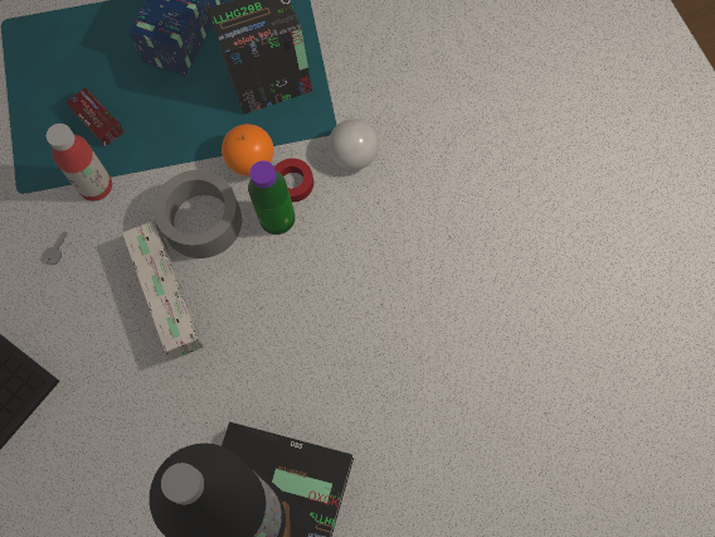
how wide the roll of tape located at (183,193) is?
Roughly 10 cm
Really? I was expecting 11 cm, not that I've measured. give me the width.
Roughly 10 cm
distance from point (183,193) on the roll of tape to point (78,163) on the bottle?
Roughly 14 cm
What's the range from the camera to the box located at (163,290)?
Roughly 122 cm
